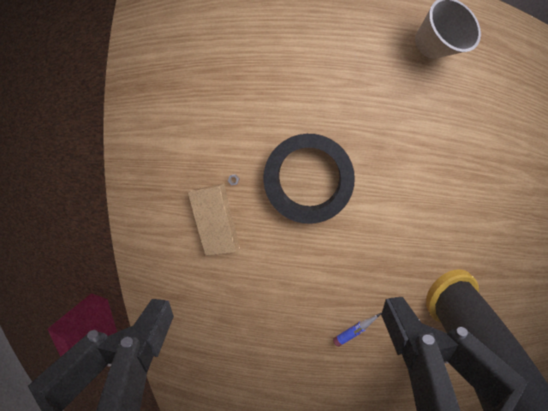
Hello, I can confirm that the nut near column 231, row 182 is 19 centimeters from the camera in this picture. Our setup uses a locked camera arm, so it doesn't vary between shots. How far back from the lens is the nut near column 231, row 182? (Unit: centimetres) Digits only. 19
